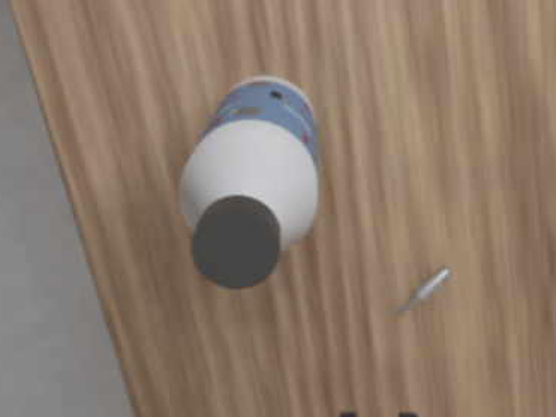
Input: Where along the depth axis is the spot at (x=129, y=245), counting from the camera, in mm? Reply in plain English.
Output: I'd estimate 439 millimetres.
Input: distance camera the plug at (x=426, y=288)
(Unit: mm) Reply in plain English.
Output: It's 431 millimetres away.
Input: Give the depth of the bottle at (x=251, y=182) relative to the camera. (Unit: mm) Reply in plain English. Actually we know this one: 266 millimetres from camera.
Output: The answer is 266 millimetres.
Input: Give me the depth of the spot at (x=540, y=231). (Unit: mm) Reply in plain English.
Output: The depth is 425 millimetres.
